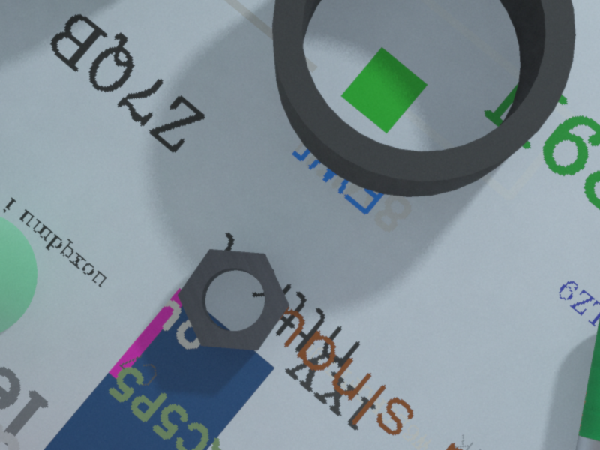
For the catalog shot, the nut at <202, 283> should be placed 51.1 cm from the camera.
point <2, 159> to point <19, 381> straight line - 7.7 cm
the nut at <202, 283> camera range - 43.7 cm
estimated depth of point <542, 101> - 41 cm
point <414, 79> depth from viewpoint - 45.9 cm
